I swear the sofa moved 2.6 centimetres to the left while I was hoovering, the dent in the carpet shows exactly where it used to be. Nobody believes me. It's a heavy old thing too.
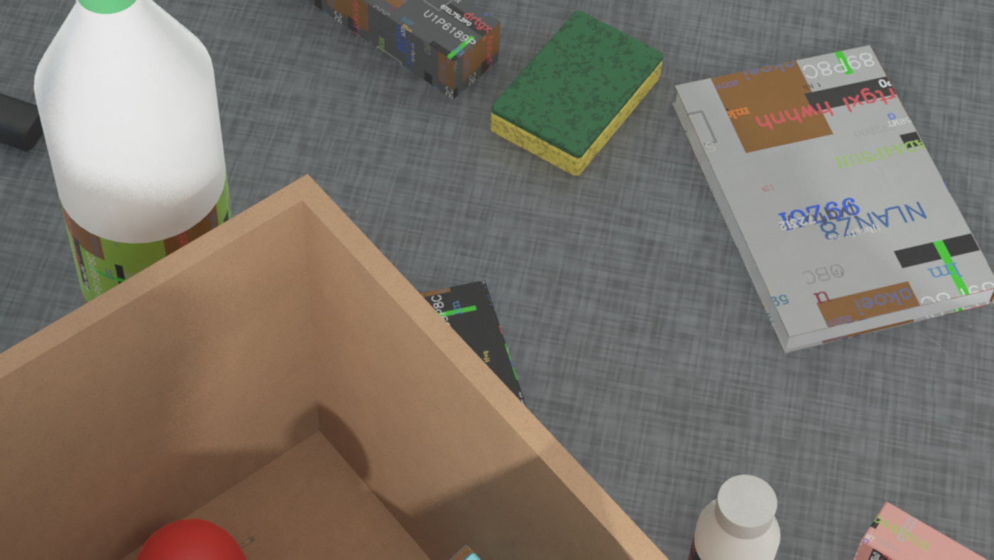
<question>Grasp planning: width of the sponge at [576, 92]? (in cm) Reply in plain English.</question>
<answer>7.2 centimetres, roughly.</answer>
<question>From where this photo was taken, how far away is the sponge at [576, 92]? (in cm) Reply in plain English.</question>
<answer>The depth is 124.4 centimetres.</answer>
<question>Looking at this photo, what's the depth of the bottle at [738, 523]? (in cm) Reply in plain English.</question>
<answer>That's 97.5 centimetres.</answer>
